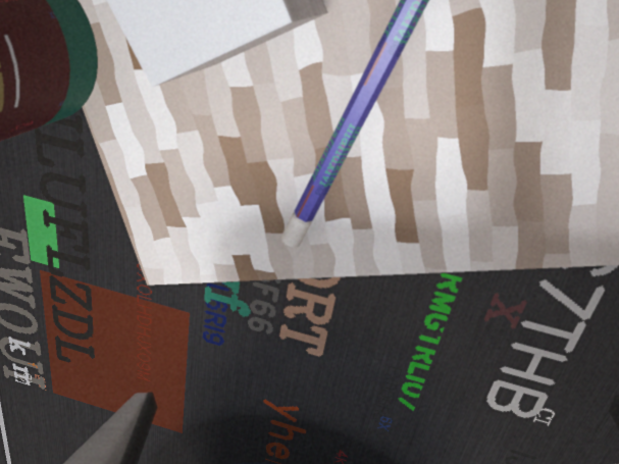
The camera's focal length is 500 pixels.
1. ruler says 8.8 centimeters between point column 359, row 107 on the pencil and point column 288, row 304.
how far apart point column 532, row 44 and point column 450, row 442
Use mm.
164
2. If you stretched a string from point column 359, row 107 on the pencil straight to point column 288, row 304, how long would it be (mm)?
88
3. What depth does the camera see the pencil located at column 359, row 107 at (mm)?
156
